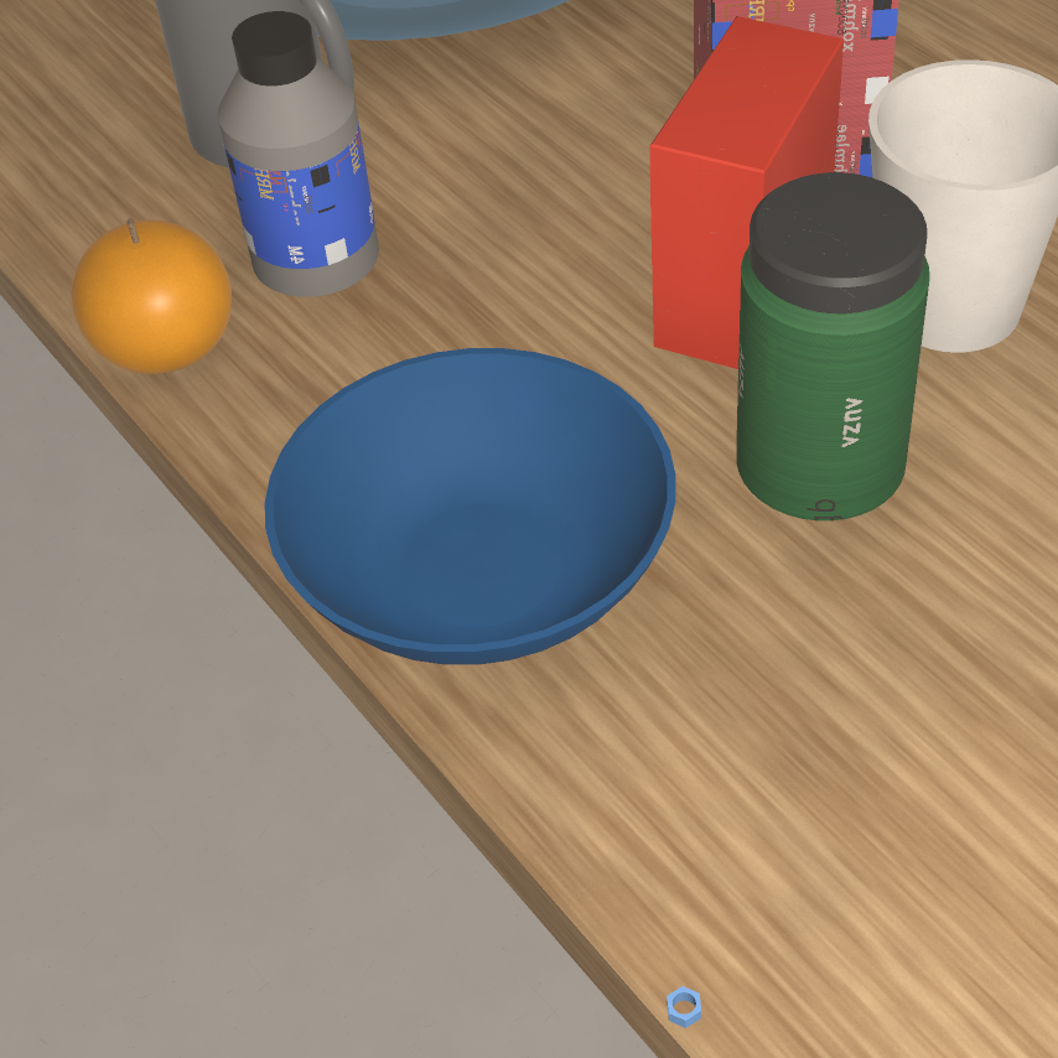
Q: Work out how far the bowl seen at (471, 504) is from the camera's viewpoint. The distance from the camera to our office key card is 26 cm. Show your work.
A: Physical size ~ 13.9 cm
Opposite edges: (265, 506), (674, 506)
Size in the image = 674 - 265 = 409 px
Focal length ~ 1850 px
Depth = focal length * physical size / size in the image = 1850 * 13.9 / 409 = 62.9 cm
